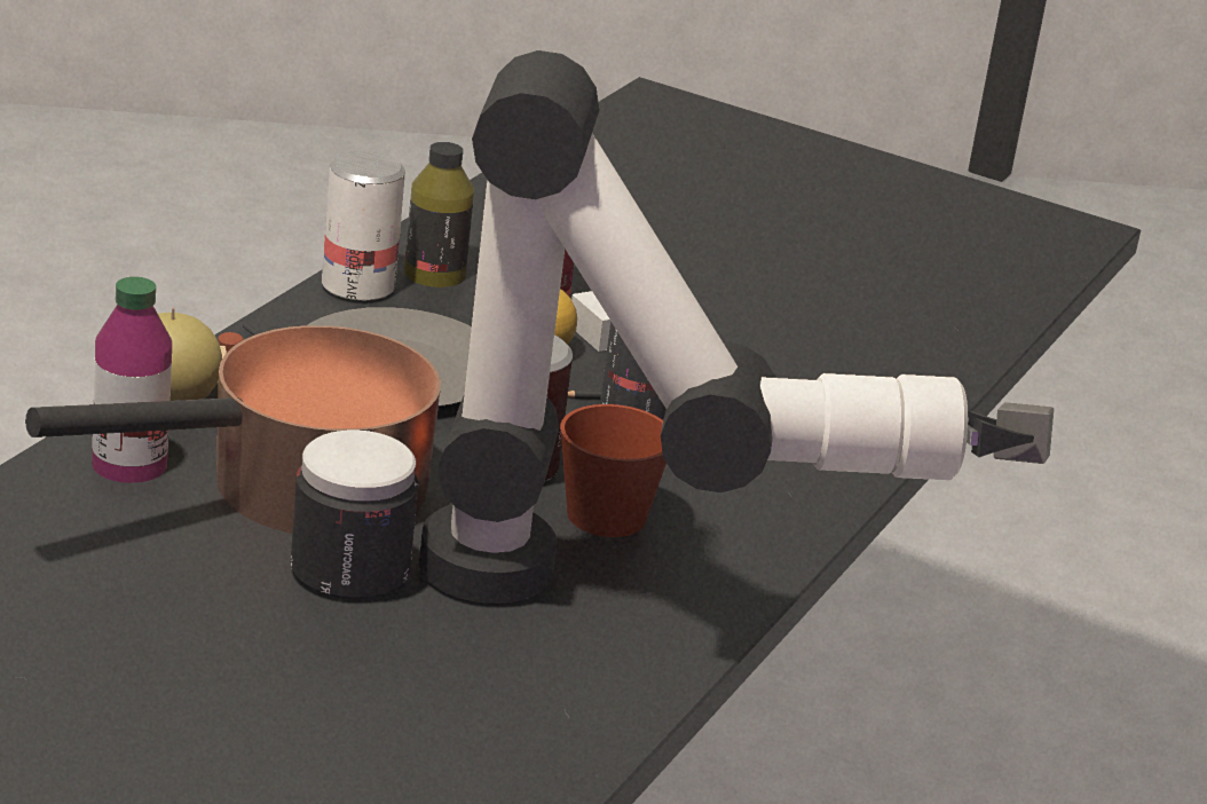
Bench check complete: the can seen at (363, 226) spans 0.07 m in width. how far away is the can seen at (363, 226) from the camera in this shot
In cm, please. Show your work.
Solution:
Real span = 7.0 cm (given)
Edge pixels: (326, 223), (400, 229)
Span in pixels = sqrt((400 - 326)^2 + (229 - 223)^2) = 74 px
Focal length ≈ 2680 px
Distance = focal length * real span / span in pixels = 2680 * 7.0 / 74 = 253.5 cm
